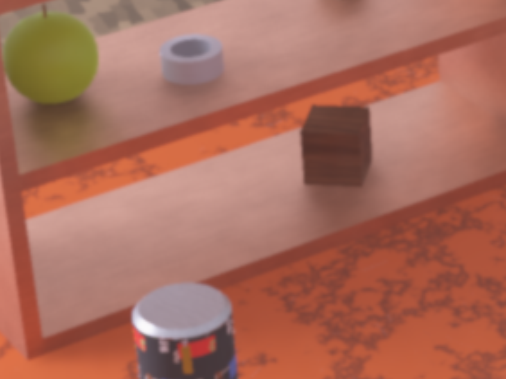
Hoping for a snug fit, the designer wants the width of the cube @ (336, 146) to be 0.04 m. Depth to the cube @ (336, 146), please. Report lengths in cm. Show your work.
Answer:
Actual size ≈ 5.6 cm
Endpoints: (302, 145), (370, 145)
Size in pixels = 370 - 302 = 68 px
Focal length ≈ 2320 px
Depth = focal length · actual size / size in pixels = 2320 · 5.6 / 68 = 191.1 cm
